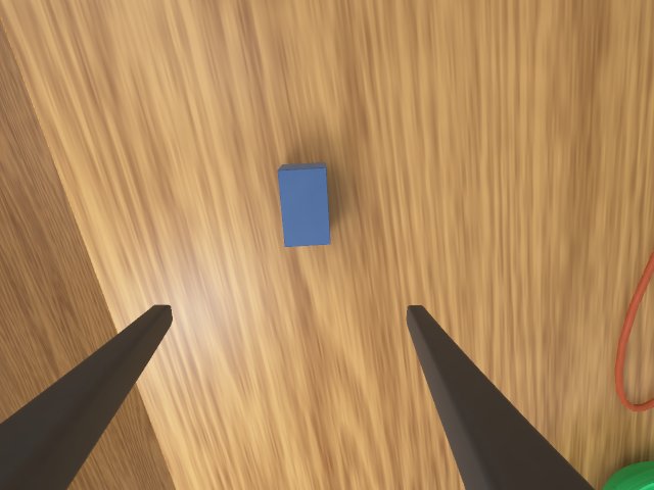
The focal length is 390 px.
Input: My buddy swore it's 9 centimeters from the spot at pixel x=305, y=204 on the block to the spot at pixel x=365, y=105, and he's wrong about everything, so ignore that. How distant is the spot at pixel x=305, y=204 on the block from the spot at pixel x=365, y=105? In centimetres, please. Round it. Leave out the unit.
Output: 8
